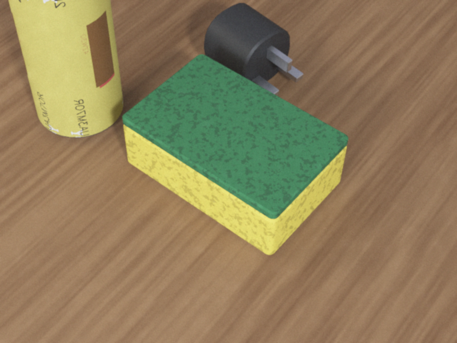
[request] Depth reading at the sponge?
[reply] The depth is 0.411 m.
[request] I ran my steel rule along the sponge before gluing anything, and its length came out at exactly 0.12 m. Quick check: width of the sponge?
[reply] 0.082 m wide.
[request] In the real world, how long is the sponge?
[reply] No need to estimate: it's 0.12 m.
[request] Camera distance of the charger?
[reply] The camera is 0.496 m from the charger.
